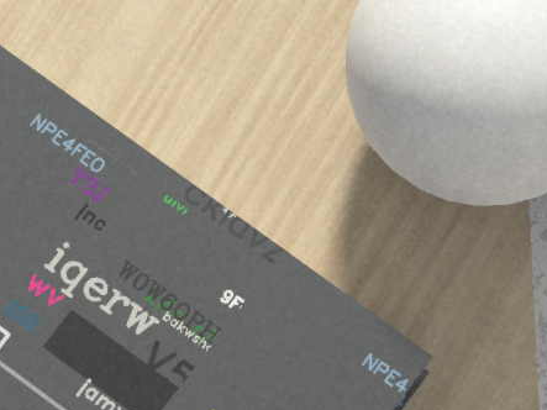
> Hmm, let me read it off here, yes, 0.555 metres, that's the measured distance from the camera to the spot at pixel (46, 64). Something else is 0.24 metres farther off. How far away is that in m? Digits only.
0.795
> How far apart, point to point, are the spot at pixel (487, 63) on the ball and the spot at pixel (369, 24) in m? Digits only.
0.027
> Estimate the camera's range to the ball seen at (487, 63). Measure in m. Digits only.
0.497
